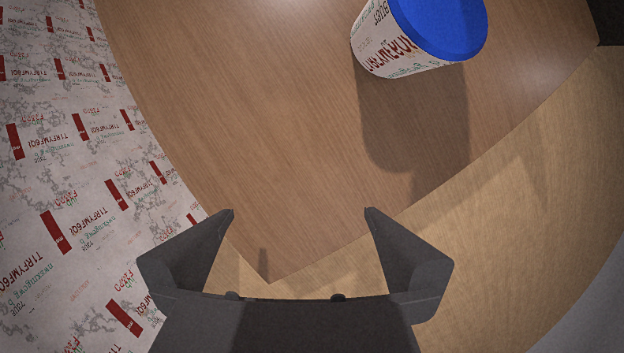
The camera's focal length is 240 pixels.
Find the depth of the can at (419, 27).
100 mm
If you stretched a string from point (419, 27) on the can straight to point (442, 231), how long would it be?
1152 mm
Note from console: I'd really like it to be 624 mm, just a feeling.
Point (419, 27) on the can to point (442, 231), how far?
1152 mm
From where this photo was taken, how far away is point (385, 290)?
1113 mm
